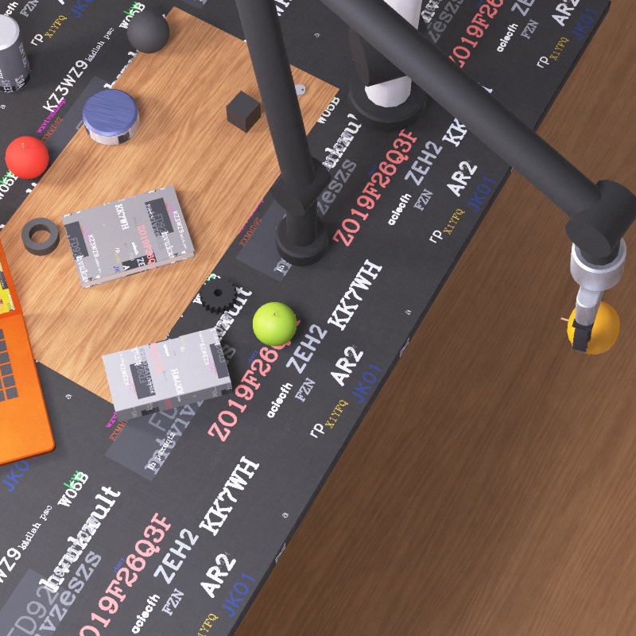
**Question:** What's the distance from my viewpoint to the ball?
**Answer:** 2.56 m.

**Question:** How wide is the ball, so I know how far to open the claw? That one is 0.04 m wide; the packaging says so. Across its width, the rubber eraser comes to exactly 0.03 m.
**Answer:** 0.04 m.

